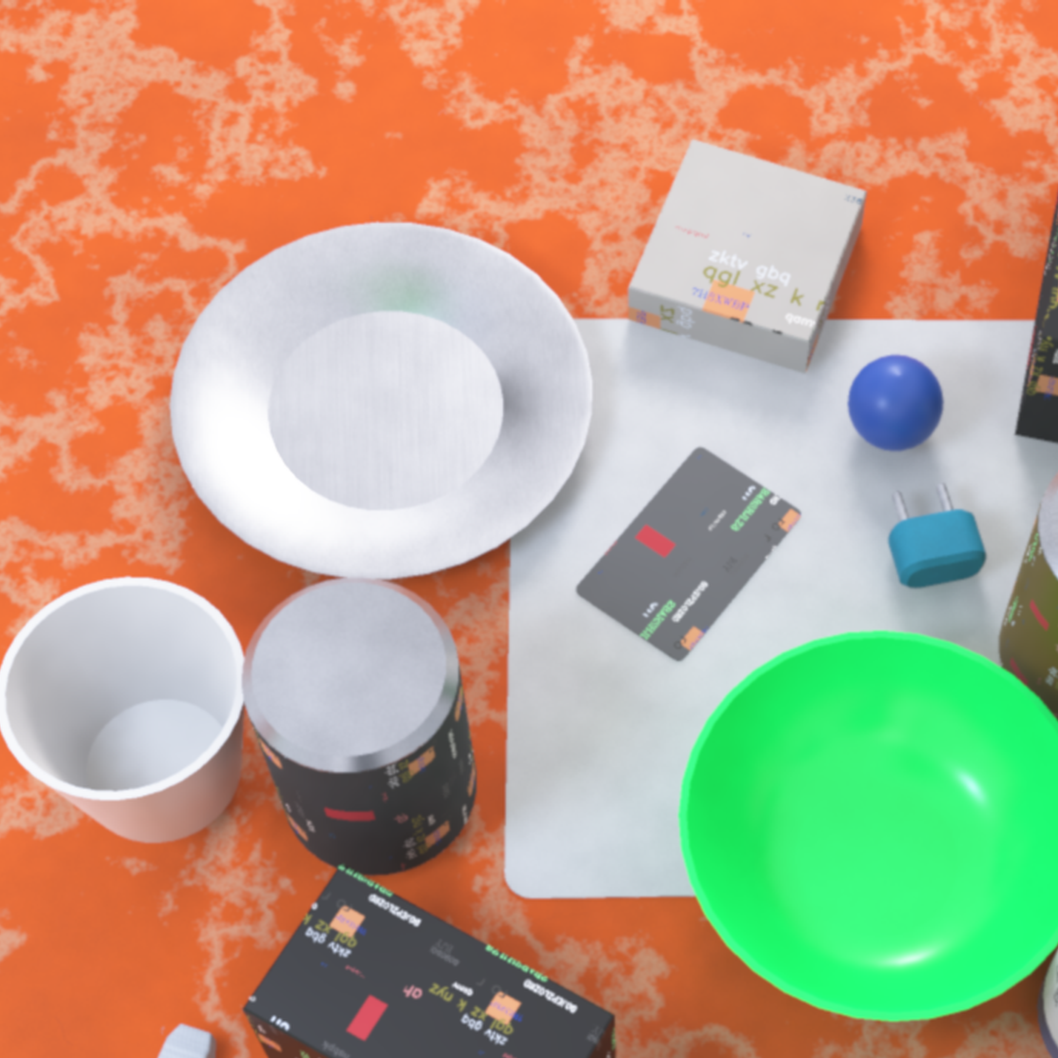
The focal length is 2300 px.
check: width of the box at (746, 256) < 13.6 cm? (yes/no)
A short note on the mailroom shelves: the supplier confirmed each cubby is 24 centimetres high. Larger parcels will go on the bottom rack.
Yes

